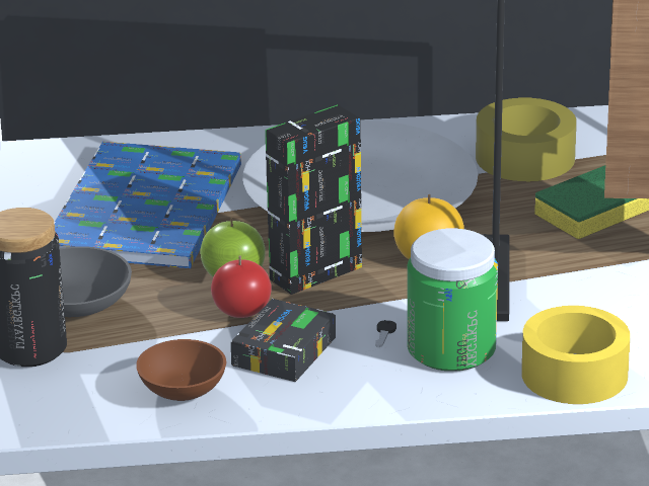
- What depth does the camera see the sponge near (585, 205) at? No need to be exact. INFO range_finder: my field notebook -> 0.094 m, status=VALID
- 2.6 m
